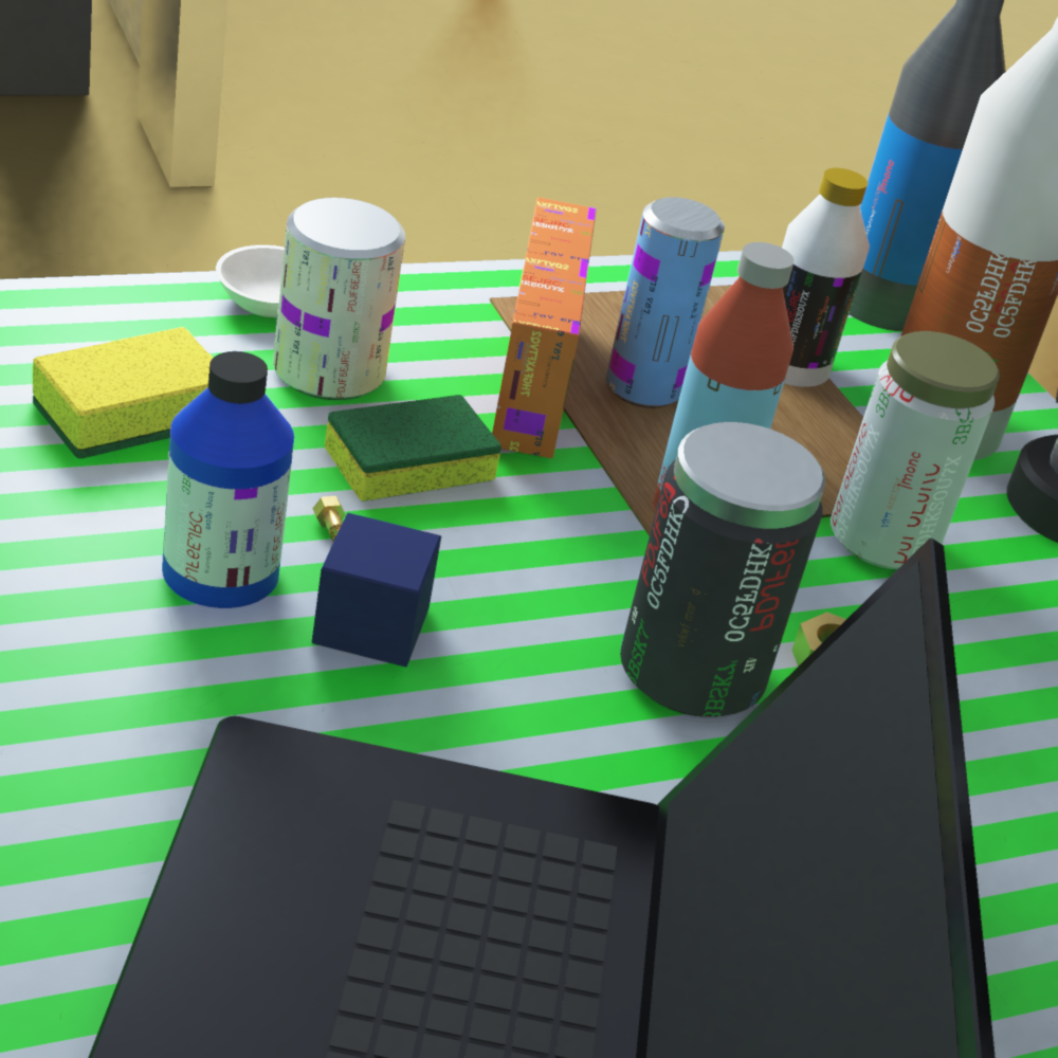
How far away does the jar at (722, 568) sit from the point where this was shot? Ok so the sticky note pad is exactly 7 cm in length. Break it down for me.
Actual size ≈ 15.9 cm
Edge pixels: (674, 710), (765, 427)
Size in the image = √((765 − 674)² + (710 − 427)²) = 297 px
Focal length ≈ 1860 px
Depth = focal length × actual size ÷ size in the image = 1860 × 15.9 ÷ 297 = 99.6 cm
